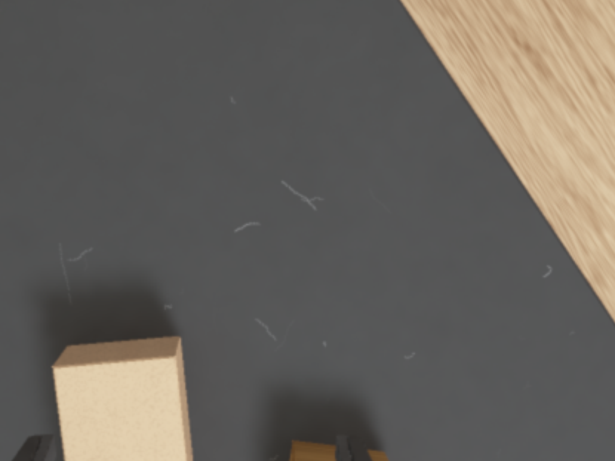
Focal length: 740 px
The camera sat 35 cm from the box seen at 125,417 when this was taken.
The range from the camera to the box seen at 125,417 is 35 cm.
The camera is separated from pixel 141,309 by 38 cm.
